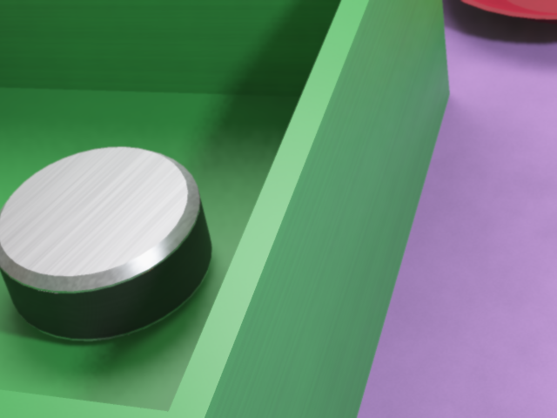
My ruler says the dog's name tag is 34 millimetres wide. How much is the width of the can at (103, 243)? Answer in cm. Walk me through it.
Distance ≈ 49.5 cm
Endpoints: (0, 269), (204, 218)
Size in the image = √((204 - 0)² + (269 - 218)²) = 210 px
Focal length ≈ 1270 px
True size = distance · size in the image / focal length = 49.5 · 210 / 1270 = 8.2 cm
